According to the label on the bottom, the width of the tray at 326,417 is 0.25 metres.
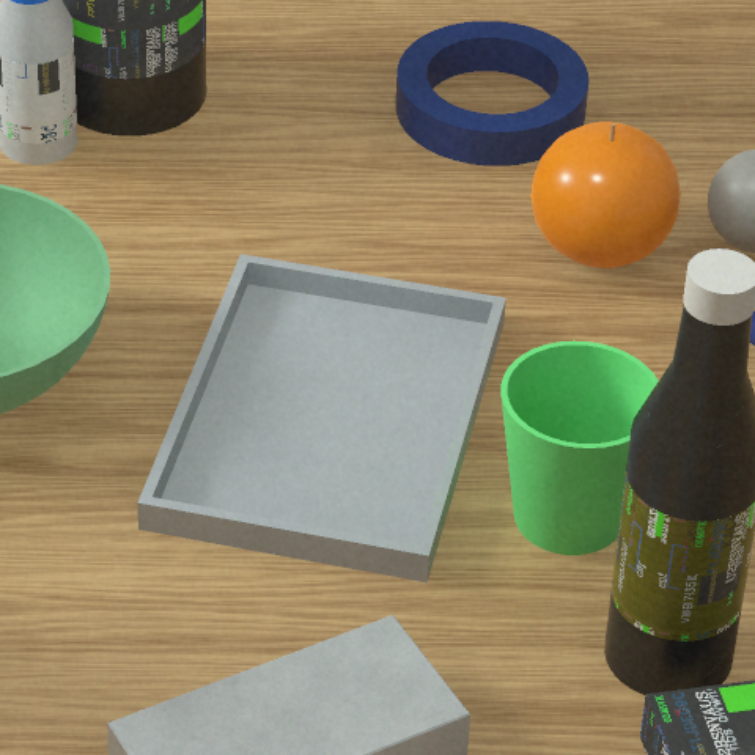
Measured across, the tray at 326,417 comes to 0.25 metres.
